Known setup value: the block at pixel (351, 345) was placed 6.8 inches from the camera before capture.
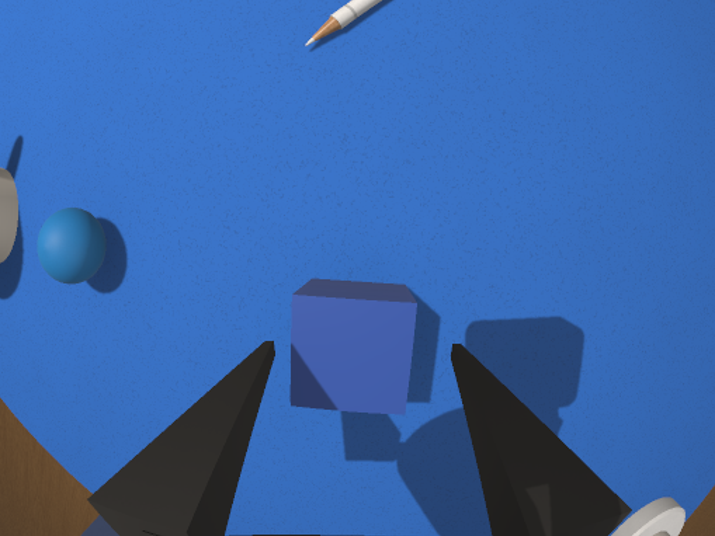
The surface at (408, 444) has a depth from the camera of 9.5 inches.
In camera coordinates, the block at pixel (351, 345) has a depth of 6.8 inches.
